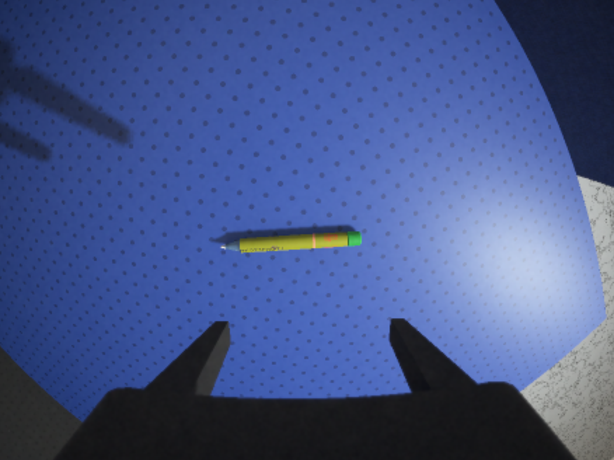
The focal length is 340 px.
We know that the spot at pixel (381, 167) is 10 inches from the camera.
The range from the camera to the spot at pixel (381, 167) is 10 inches.
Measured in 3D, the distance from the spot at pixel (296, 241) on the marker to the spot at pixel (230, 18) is 6.9 inches.
